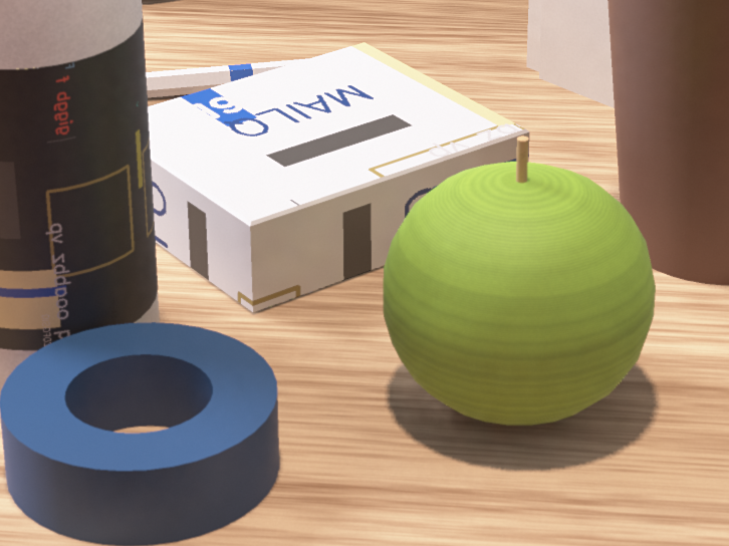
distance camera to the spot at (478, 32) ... 0.71 m
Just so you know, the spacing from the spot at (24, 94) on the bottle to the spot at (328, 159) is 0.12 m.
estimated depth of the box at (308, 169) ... 0.61 m
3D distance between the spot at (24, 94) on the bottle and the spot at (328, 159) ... 0.12 m
